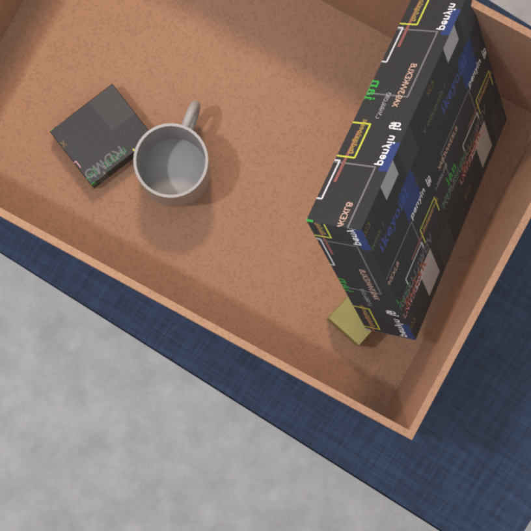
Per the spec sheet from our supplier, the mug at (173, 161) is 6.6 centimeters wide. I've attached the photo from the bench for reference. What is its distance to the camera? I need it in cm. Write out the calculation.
Actual size ≈ 6.6 cm (from the question)
Endpoints: (133, 161), (206, 150)
Apparent size = √((206 − 133)² + (161 − 150)²) = 74 px
Focal length ≈ 1190 px
Distance from the camera = focal length × actual size ÷ apparent size = 1190 × 6.6 ÷ 74 = 106.1 cm
